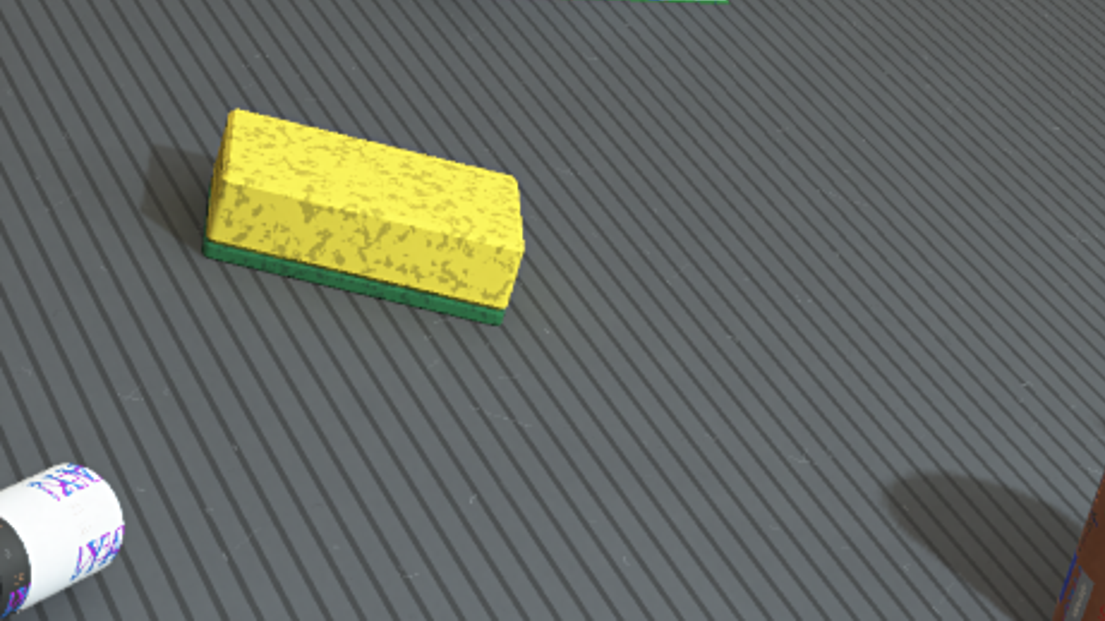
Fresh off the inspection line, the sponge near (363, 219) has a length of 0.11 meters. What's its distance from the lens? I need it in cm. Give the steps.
True size = 11.0 cm (as stated)
Opposite edges: (213, 181), (520, 255)
Apparent size = √((520 - 213)² + (255 - 181)²) = 316 px
Focal length ≈ 3680 px
Depth = focal length · true size / apparent size = 3680 · 11.0 / 316 = 128.1 cm
